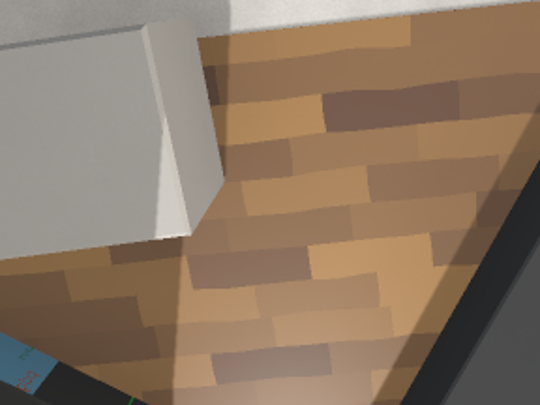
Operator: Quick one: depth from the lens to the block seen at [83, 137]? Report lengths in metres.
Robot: 0.159 metres
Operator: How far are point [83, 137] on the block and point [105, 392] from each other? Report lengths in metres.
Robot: 0.11 metres
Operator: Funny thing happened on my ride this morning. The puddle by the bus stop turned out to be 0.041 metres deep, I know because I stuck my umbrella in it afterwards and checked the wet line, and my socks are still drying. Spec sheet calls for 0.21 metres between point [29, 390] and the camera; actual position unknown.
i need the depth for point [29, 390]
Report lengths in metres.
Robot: 0.219 metres
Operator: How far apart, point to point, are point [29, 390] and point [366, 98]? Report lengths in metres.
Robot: 0.14 metres
